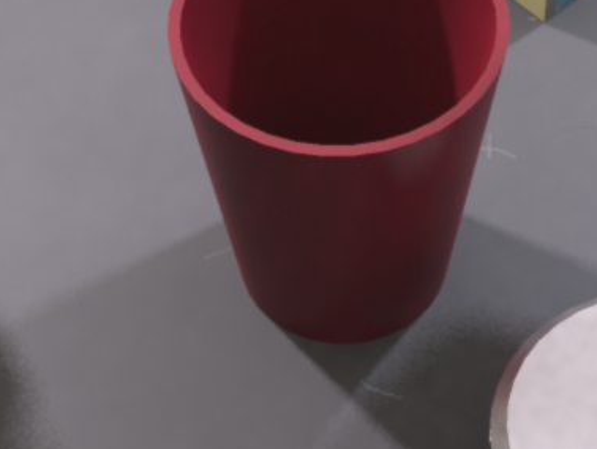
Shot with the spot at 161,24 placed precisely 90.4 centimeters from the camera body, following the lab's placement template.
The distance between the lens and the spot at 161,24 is 90.4 centimeters.
